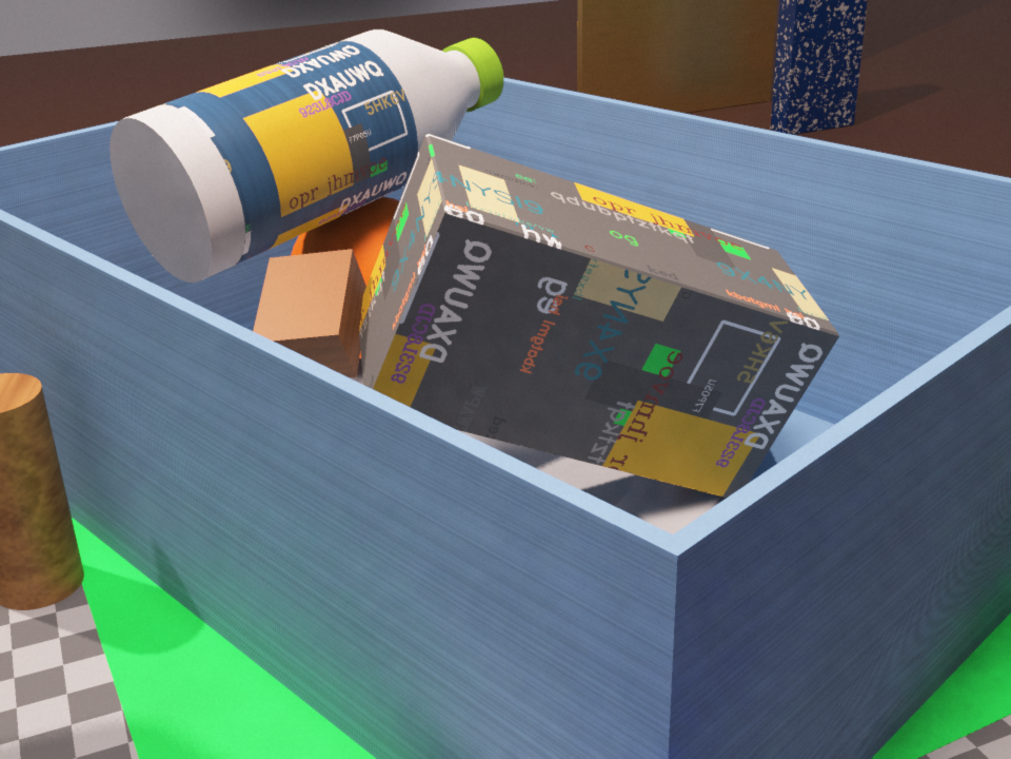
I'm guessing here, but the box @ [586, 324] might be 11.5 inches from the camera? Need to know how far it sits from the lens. 14.7 inches
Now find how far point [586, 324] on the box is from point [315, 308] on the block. 3.7 inches
